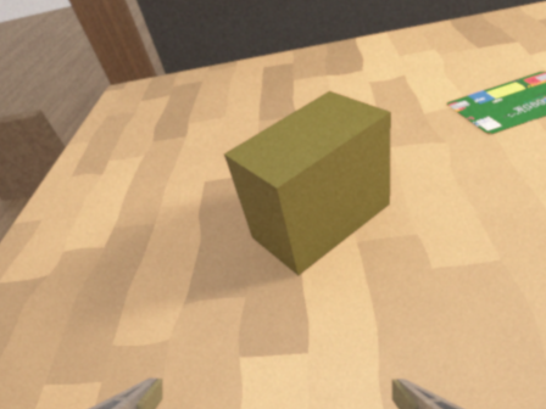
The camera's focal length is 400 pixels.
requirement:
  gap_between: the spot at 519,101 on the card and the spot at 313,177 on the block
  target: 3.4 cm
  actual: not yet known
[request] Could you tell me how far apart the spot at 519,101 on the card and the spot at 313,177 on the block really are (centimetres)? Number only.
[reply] 20.8
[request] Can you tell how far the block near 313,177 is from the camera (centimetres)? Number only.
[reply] 19.5
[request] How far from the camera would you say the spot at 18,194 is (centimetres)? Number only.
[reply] 169
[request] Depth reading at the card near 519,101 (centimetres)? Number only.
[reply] 30.5
